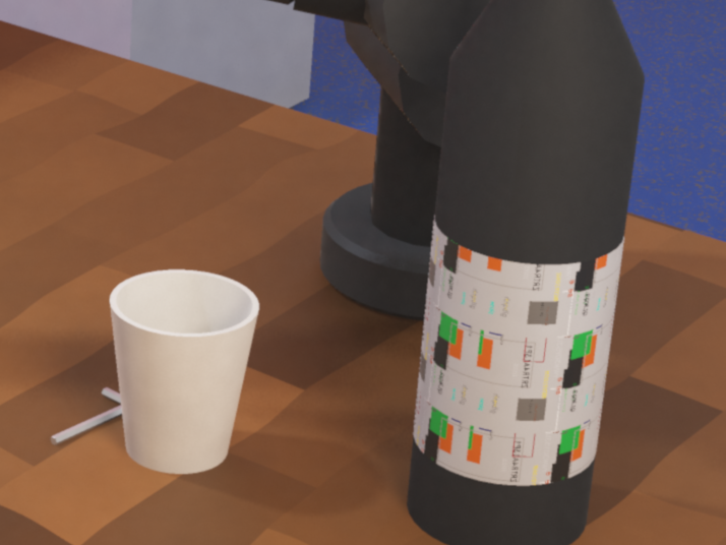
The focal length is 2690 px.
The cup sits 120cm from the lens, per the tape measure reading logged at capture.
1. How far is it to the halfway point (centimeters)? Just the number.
60
